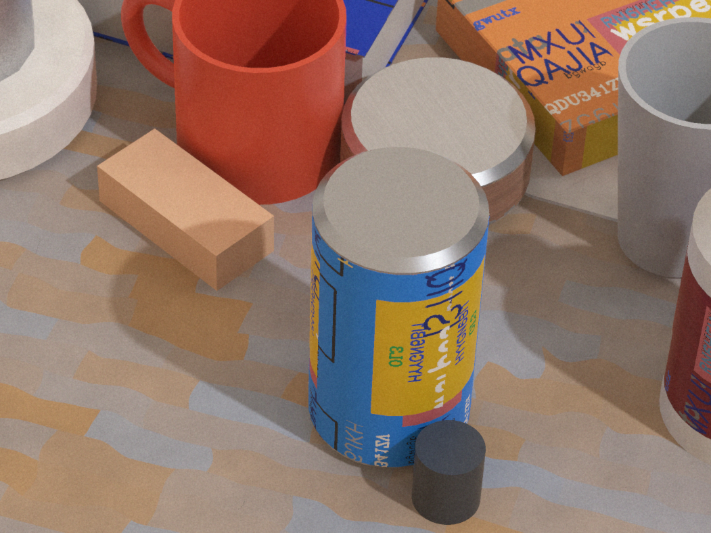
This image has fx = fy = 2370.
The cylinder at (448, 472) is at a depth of 91 cm.
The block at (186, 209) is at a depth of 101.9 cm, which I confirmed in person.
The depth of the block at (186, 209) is 101.9 cm.
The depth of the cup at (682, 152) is 96.2 cm.
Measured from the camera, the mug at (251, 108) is 101 cm away.
